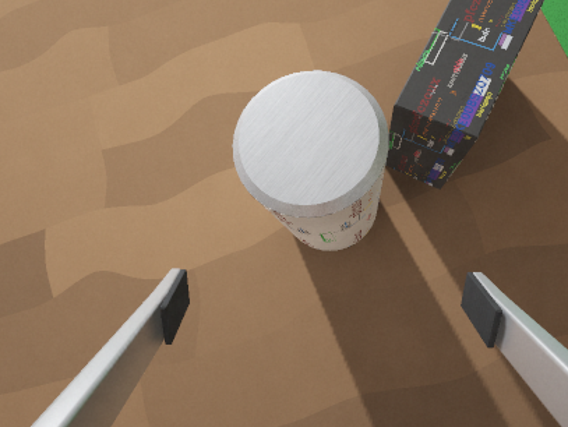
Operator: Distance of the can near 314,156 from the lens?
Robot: Estimated at 5.9 in.
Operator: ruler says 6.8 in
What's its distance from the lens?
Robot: That's 6.8 in.
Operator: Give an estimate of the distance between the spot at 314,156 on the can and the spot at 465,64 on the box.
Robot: 4.4 in
